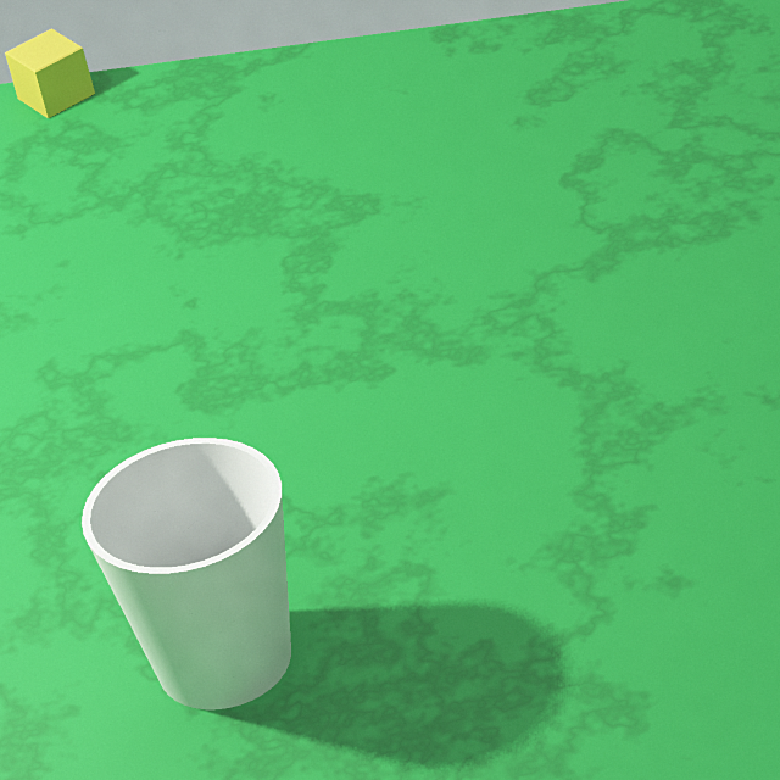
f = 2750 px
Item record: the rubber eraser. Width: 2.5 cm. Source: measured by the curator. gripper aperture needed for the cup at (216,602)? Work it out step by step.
Depth ≈ 98.8 cm
Opposite edges: (123, 612), (283, 532)
Size in pixels = √((283 − 123)² + (612 − 532)²) = 179 px
True size = depth × size in pixels / focal length = 98.8 × 179 / 2750 = 6.4 cm
